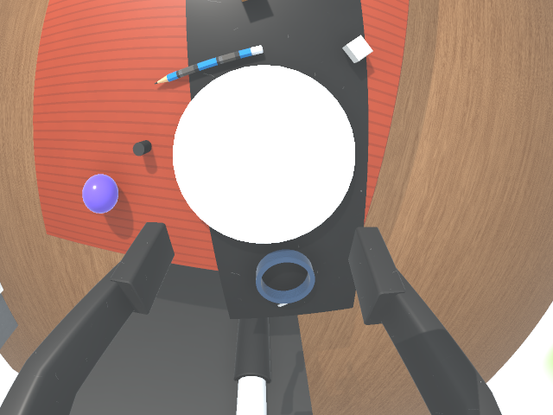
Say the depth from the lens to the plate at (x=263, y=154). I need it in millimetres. around 320 millimetres
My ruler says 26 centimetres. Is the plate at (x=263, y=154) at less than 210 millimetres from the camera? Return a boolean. false
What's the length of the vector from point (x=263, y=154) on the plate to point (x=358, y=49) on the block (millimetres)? around 148 millimetres
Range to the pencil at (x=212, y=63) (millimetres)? around 217 millimetres
